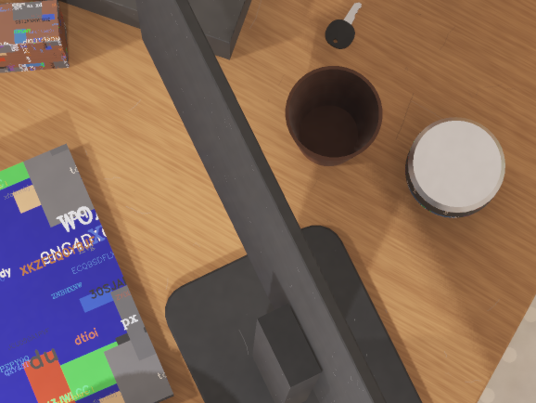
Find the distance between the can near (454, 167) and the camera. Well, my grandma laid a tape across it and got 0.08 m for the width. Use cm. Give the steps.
Real size = 8.0 cm (given)
Endpoints: (411, 146), (498, 189)
Apparent size = √((498 − 411)² + (189 − 146)²) = 97 px
Focal length ≈ 1800 px
Distance = focal length × real size / apparent size = 1800 × 8.0 / 97 = 148.5 cm
